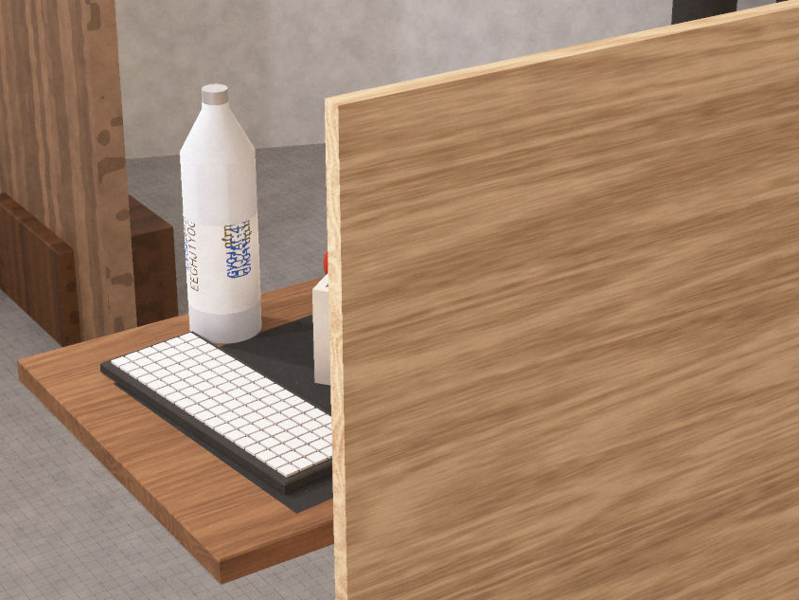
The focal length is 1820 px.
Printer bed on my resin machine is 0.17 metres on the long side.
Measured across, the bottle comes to 0.09 metres.
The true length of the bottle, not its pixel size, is 0.32 metres.
